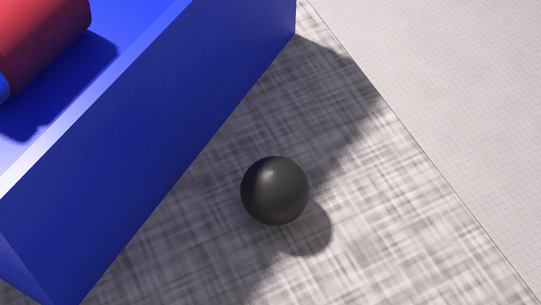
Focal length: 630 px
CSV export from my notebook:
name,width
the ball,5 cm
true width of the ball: 5 cm
